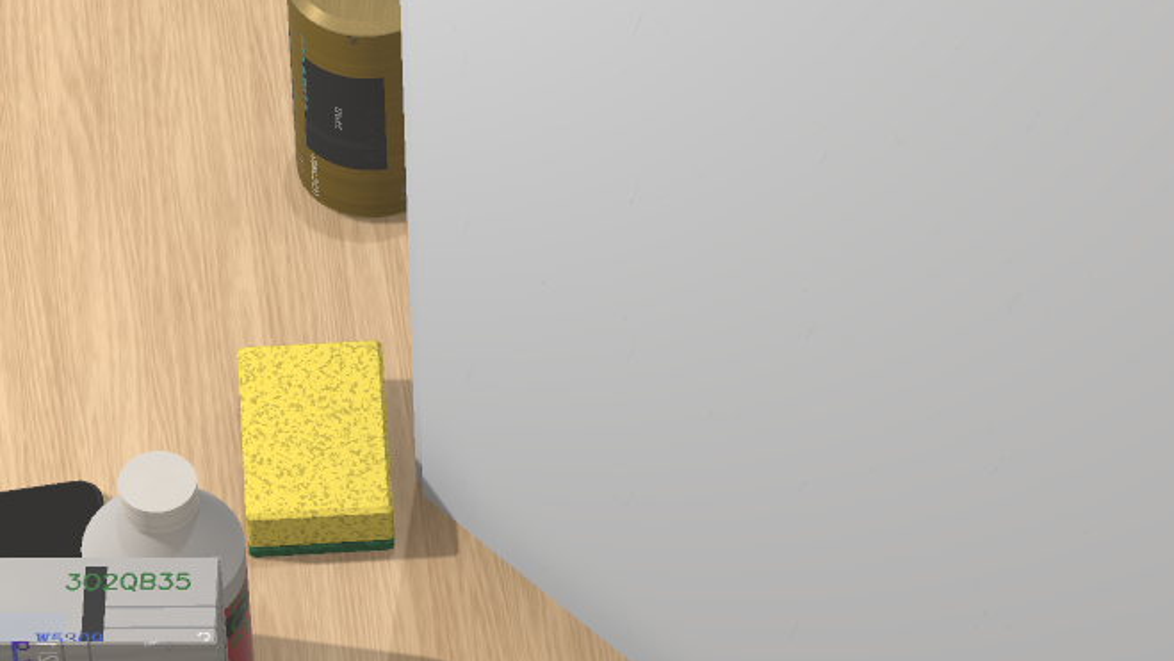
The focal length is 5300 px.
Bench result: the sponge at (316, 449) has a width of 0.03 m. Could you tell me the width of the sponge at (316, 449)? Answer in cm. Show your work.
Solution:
Physical span ≈ 3.0 cm, as given
Answer: 3.0 cm
